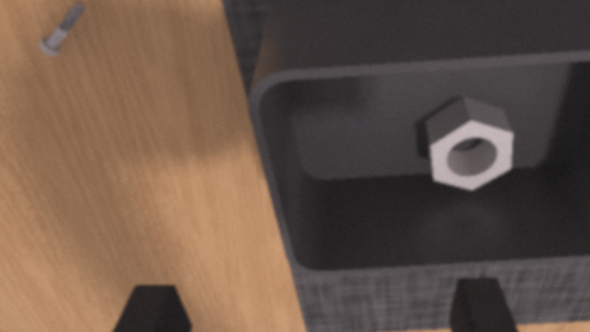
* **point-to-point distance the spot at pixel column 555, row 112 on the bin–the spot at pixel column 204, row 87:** 174mm
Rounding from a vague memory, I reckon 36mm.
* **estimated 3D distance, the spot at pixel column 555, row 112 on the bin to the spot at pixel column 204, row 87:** 174mm
